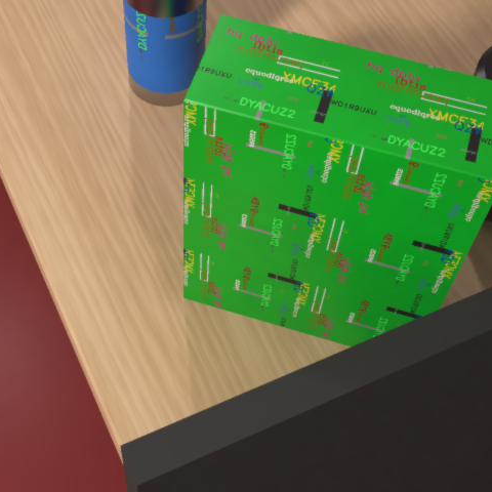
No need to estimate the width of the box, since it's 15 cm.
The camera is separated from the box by 45 cm.
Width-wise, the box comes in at 15 cm.
